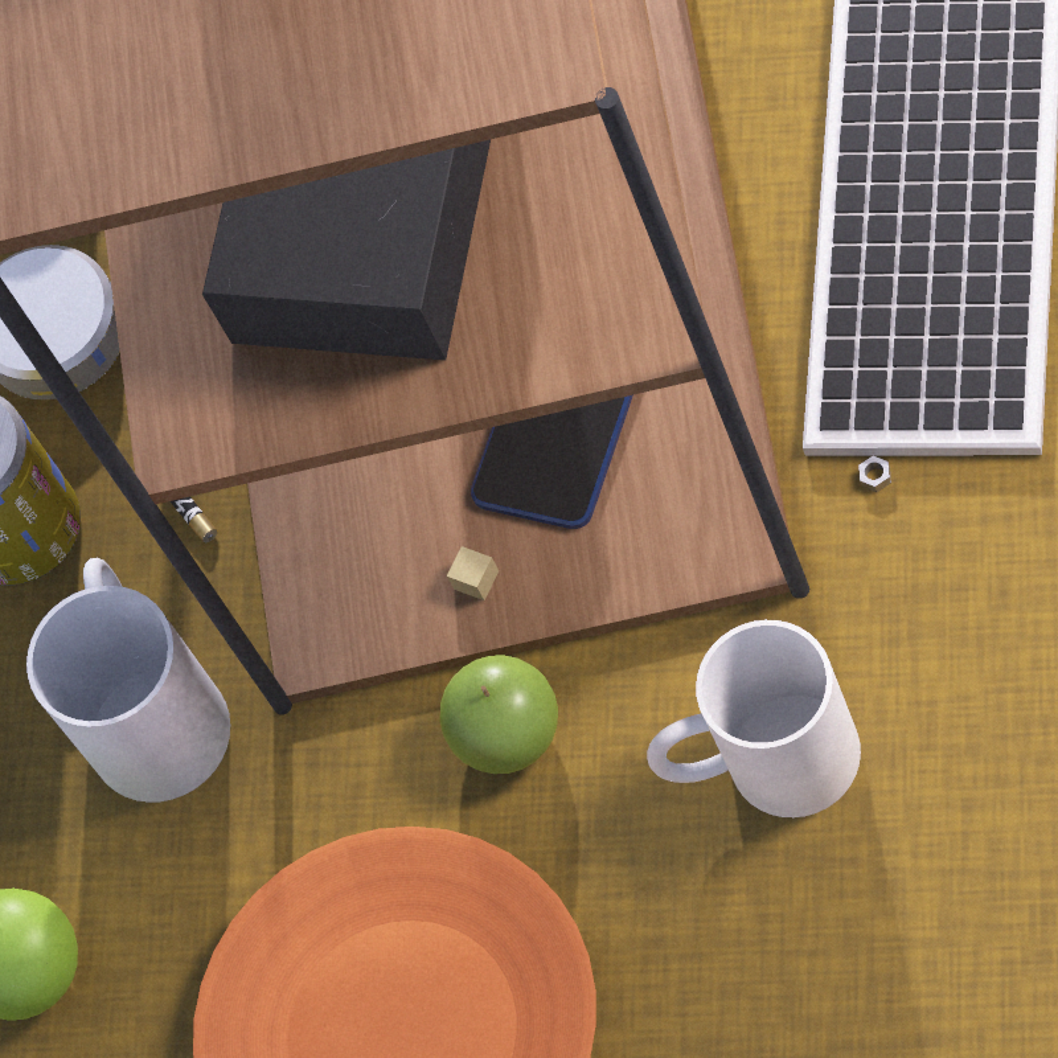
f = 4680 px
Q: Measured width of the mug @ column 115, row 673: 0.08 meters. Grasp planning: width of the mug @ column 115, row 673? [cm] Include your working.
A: Real size ~ 8.0 cm (as stated)
So the width is 8.0 cm.
